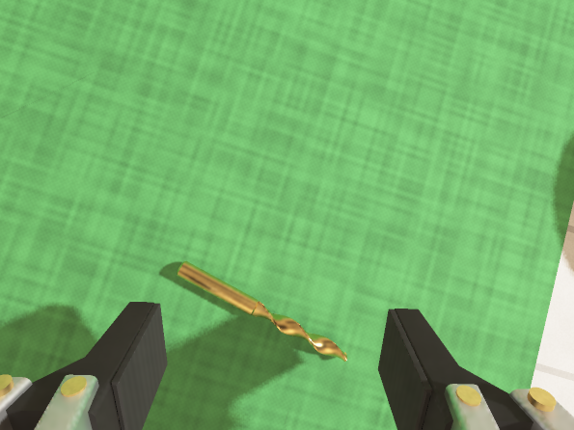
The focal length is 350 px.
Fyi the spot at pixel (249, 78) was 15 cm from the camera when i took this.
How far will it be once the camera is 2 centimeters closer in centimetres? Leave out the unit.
13
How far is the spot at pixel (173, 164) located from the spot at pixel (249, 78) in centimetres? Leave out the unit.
5
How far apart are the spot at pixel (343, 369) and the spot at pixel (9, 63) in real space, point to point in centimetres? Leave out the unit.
18.9
